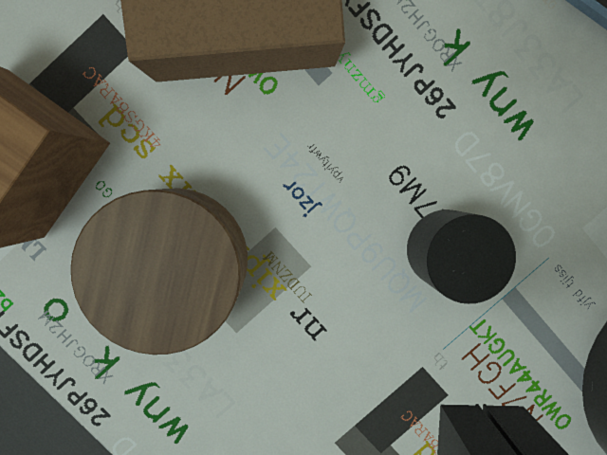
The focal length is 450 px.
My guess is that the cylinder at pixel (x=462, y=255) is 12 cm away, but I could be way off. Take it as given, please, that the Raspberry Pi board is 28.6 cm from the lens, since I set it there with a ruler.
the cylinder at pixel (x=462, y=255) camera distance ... 15.6 cm.
